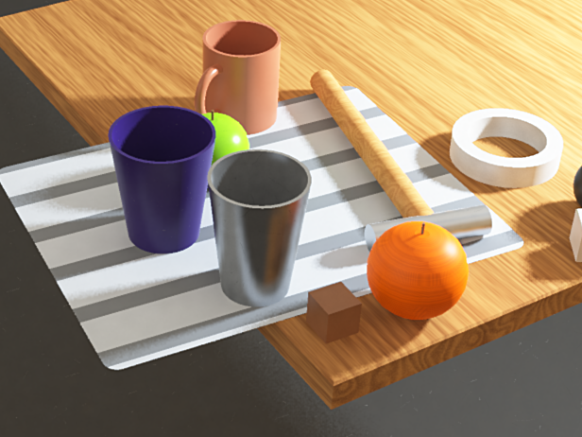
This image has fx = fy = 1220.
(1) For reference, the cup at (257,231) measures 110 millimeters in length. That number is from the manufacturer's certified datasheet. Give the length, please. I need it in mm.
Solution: 110 millimeters
